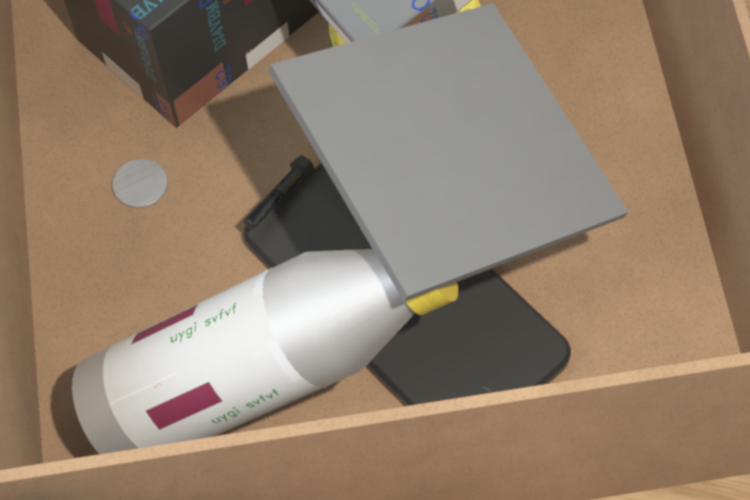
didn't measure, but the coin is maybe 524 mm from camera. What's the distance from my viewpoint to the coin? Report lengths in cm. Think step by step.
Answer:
Physical size ≈ 2.4 cm
Opposite edges: (112, 183), (167, 183)
Size in pixels = 167 − 112 = 55 px
Focal length ≈ 1580 px
Depth = focal length × physical size ÷ size in pixels = 1580 × 2.4 ÷ 55 = 68.9 cm
